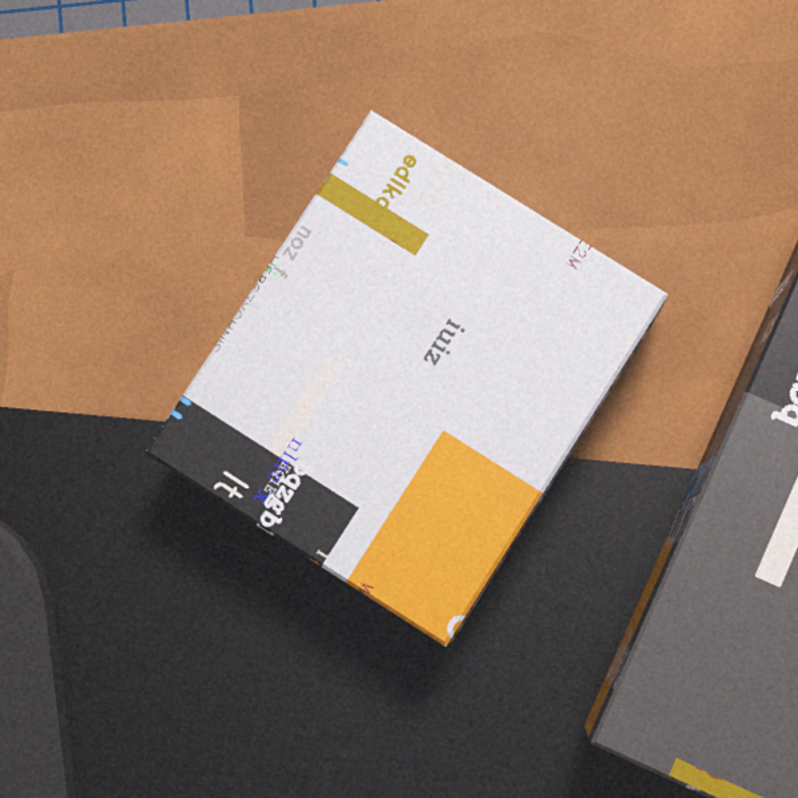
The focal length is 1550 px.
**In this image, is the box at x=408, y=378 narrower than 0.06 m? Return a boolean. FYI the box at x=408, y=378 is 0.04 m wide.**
True

